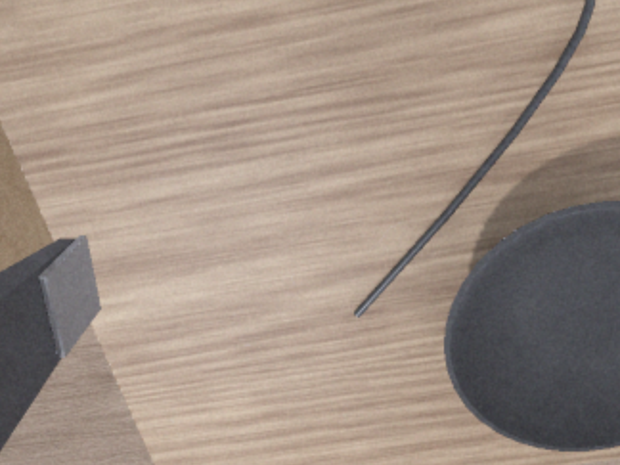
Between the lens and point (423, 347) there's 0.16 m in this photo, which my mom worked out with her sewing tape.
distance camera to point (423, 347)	0.16 m
